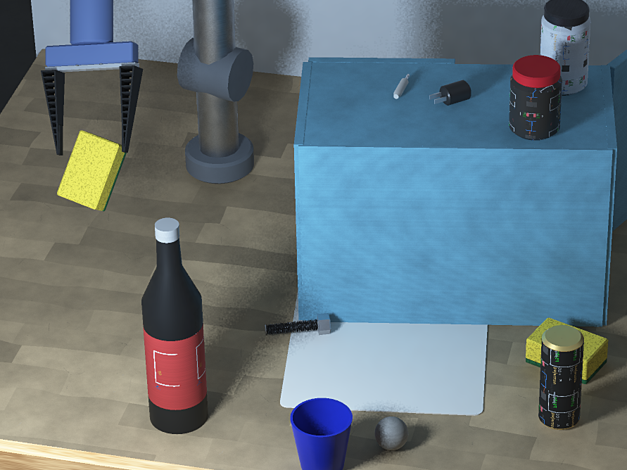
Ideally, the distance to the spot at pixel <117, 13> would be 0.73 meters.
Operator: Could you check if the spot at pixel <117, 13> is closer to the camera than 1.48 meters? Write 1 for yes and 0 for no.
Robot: 0
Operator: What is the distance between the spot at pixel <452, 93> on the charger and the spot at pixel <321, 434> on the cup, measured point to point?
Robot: 0.49 meters.
